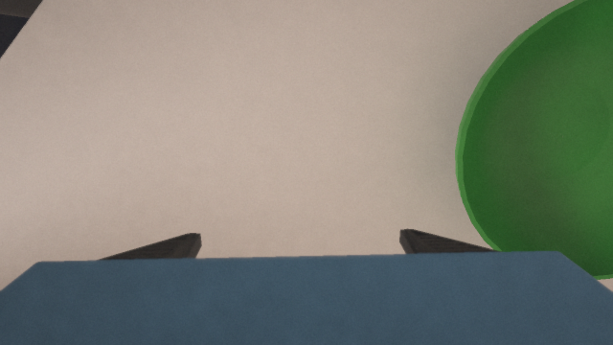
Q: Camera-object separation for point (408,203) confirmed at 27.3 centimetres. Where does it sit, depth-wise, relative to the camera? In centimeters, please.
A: 27.3 cm
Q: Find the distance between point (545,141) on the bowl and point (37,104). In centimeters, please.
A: about 36.3 cm
